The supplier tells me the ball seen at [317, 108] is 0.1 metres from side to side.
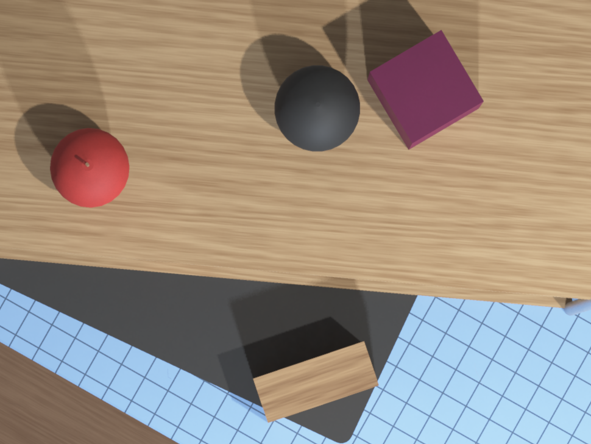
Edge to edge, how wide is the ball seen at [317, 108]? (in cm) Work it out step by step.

Physical size = 10.0 cm (as stated)
So the width is 10.0 cm.
